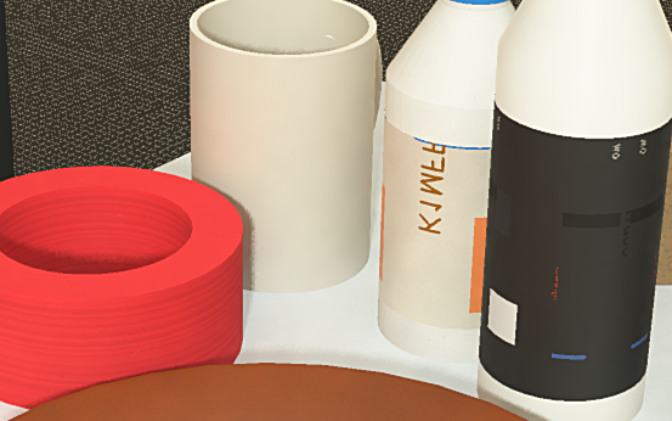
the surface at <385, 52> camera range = 2.855 m
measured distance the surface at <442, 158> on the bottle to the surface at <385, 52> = 2.129 m
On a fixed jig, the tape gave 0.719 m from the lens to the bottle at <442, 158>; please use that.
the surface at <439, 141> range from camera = 0.717 m
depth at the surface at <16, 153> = 2.452 m
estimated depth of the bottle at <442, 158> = 0.719 m
